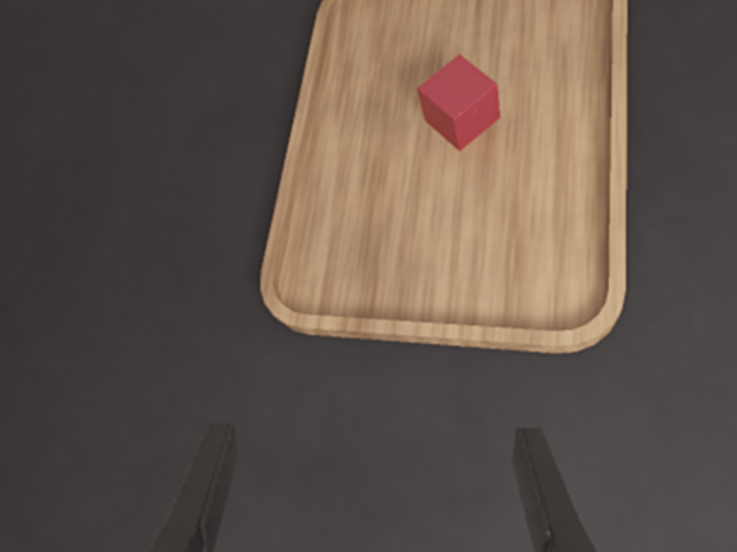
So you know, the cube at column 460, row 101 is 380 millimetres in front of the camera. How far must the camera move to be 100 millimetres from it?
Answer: 280 millimetres
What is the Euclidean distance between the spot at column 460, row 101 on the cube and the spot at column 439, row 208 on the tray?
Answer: About 64 millimetres
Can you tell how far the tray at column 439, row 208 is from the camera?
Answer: About 395 millimetres
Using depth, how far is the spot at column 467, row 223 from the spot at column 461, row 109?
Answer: About 67 millimetres
